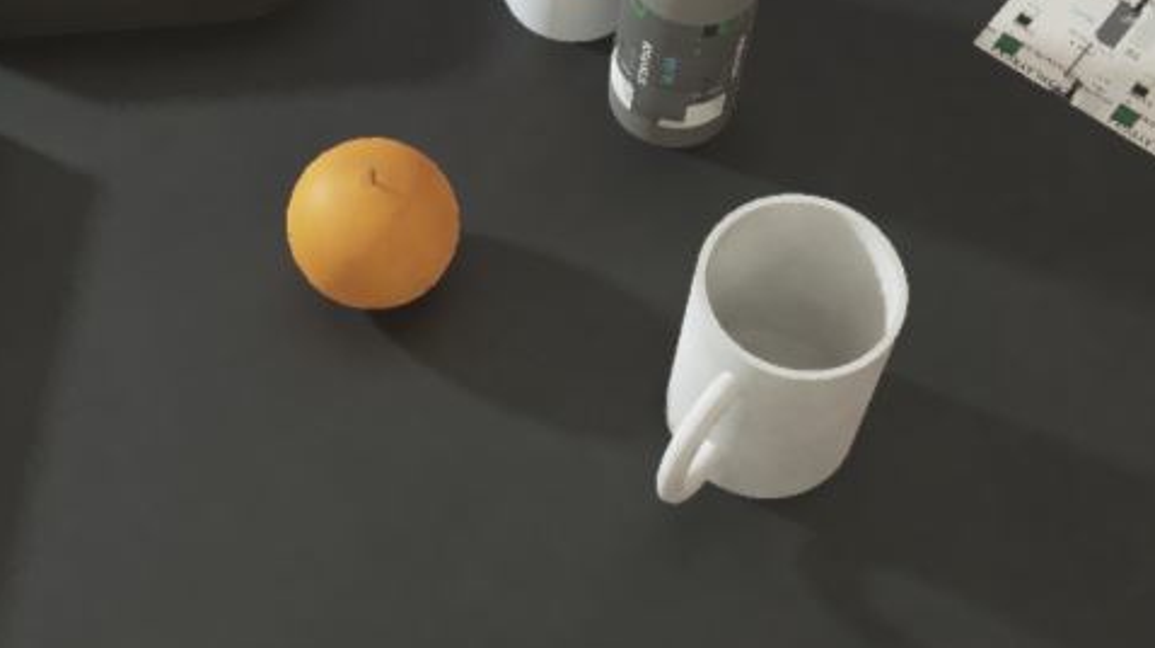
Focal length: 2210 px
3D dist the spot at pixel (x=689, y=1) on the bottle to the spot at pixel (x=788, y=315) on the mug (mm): 130
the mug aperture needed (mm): 70
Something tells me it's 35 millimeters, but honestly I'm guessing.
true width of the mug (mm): 70
